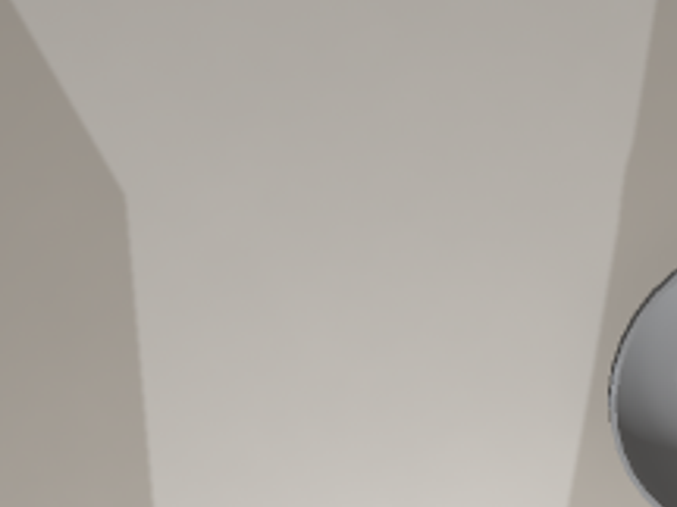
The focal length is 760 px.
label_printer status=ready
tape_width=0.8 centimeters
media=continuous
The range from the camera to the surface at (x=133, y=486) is 45 centimeters.
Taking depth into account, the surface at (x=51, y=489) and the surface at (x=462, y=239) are 28.1 centimeters apart.
